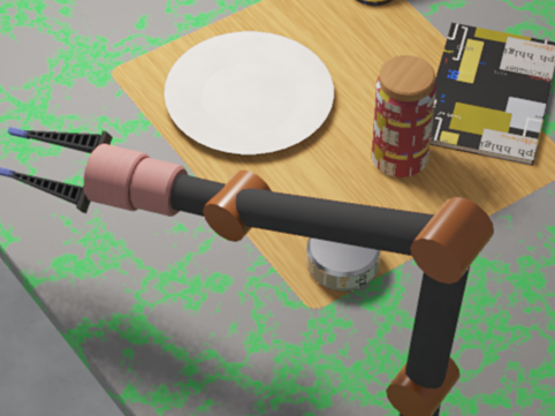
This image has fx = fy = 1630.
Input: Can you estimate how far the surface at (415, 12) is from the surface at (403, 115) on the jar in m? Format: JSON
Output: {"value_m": 0.32}
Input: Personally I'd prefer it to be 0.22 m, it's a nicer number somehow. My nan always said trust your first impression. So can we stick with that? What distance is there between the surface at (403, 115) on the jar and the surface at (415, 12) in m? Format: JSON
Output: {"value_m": 0.32}
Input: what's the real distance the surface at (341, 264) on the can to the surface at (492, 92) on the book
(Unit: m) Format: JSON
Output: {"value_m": 0.36}
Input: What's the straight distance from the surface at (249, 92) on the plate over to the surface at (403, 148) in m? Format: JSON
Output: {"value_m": 0.24}
